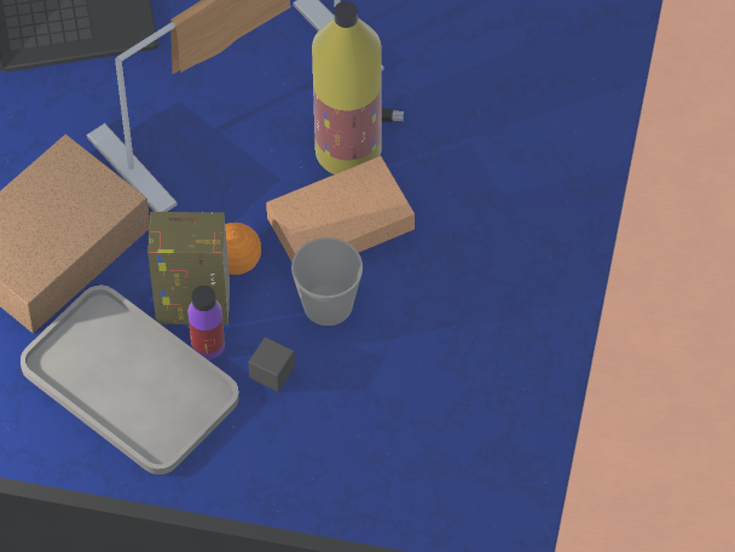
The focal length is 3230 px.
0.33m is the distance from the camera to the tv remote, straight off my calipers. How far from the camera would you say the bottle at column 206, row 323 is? 4.06m
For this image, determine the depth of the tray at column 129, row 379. 4.12m
